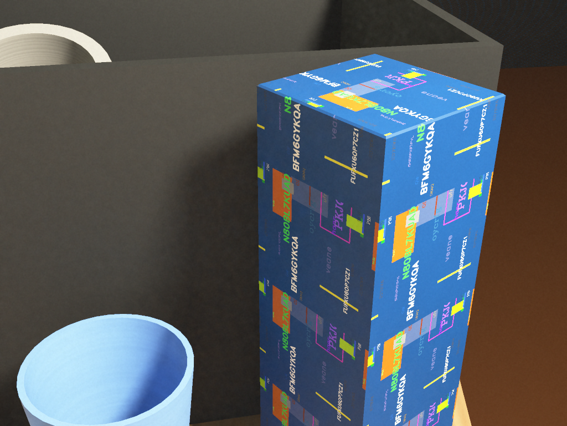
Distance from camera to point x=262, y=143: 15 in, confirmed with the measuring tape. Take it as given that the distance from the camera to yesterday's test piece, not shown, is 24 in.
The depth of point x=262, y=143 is 15 in.
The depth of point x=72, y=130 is 16.1 in.
